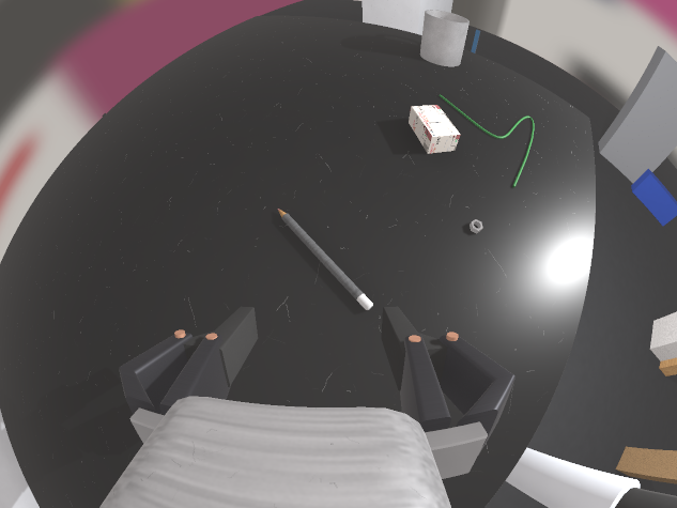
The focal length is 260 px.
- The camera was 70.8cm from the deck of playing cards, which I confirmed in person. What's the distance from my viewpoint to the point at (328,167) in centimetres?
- 30.9cm
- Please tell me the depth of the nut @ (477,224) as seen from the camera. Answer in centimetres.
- 26.2cm
